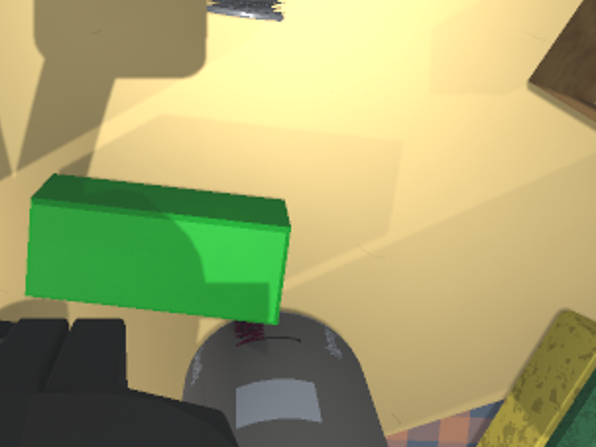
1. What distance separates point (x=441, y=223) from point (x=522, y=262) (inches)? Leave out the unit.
1
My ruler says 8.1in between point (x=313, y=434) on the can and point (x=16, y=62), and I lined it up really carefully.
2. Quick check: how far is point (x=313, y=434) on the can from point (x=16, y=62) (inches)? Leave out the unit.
8.1
